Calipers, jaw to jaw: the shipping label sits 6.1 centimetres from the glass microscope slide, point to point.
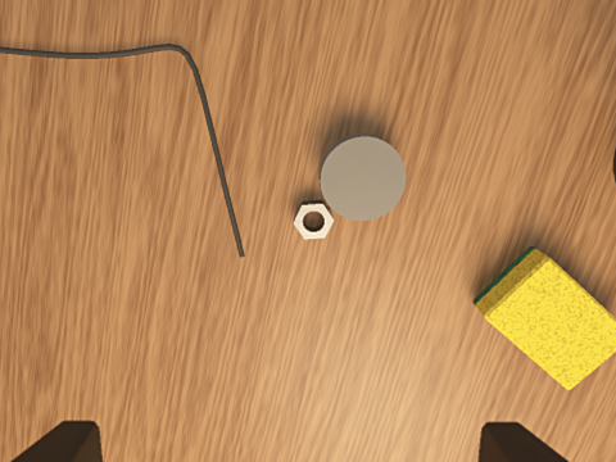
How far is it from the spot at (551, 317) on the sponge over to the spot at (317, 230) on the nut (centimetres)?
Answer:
18.3 centimetres
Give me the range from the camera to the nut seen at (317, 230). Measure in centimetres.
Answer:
37.7 centimetres
